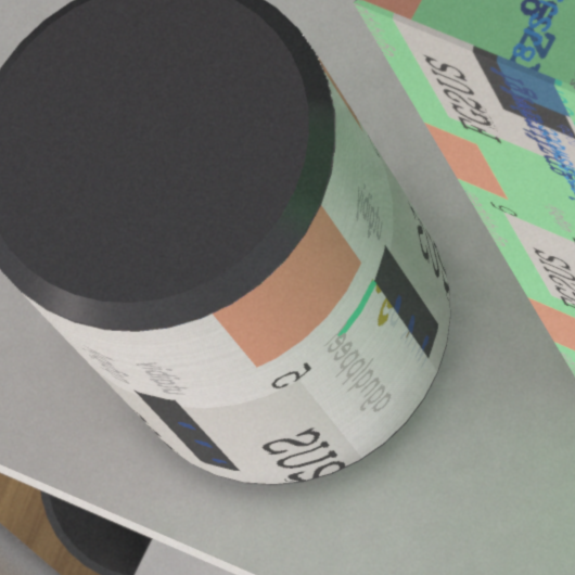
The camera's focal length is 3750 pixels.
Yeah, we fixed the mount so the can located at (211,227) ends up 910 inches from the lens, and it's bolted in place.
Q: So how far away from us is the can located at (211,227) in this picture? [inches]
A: 910 inches can't be right. It looks like about 27.9 inches.
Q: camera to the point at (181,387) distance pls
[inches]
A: It's about 29.2 inches away.
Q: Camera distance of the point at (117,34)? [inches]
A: That's 28.7 inches.
